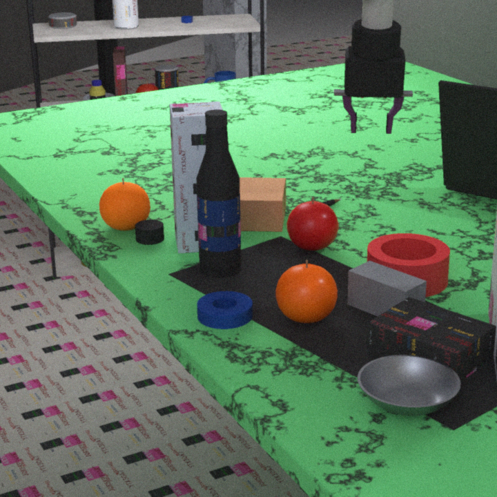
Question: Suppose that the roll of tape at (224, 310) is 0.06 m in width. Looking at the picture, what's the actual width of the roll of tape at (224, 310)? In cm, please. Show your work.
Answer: Physical span = 6.0 cm (as stated)
There's nothing to calculate: the width is 6.0 cm.
